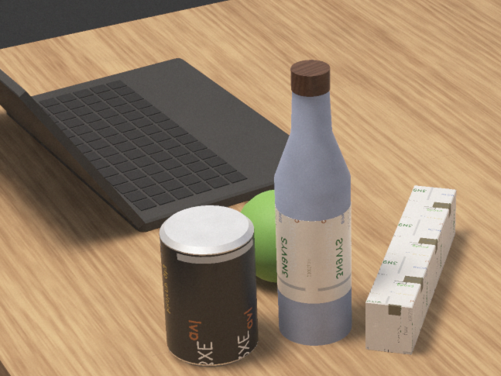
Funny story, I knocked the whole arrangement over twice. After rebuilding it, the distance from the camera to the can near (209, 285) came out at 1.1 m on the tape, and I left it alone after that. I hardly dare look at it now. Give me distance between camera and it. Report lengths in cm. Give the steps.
Depth = 110.0 cm (your figure)
So the depth is 110.0 cm.
